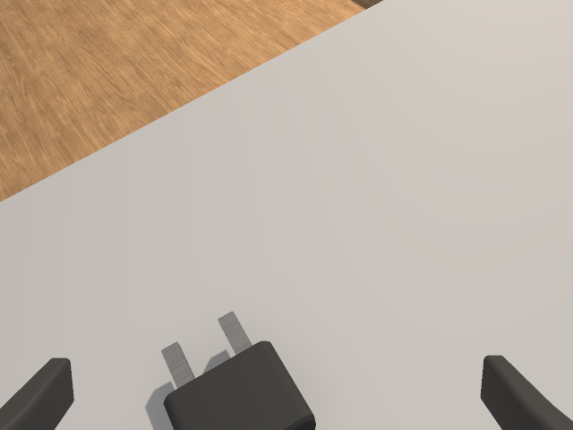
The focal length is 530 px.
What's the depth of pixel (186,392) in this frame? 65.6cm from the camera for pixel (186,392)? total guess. about 16.6cm
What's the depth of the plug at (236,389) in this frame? about 16.5cm
